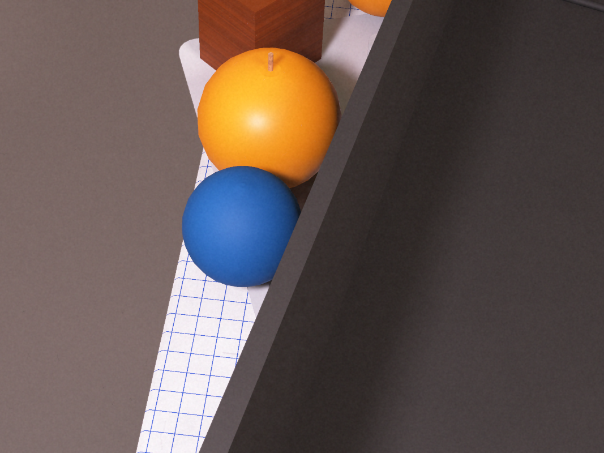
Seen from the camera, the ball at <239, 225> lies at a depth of 54.2 cm.
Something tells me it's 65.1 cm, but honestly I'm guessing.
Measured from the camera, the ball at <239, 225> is 54.2 cm away.
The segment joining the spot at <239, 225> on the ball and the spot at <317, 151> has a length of 7 cm.
